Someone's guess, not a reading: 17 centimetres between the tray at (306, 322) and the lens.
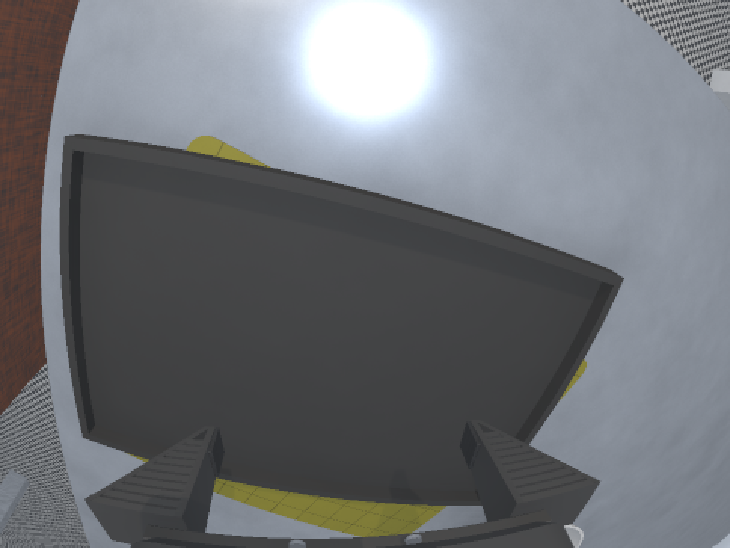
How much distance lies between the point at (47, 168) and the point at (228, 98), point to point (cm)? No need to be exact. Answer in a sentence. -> That's roughly 11 centimetres.
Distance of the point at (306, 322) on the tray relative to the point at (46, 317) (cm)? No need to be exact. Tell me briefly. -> Around 17 centimetres, point to point.
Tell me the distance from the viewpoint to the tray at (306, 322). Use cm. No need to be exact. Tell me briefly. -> Looks like 20 centimetres.
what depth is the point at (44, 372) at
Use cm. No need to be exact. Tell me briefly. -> Estimated at 107 centimetres.
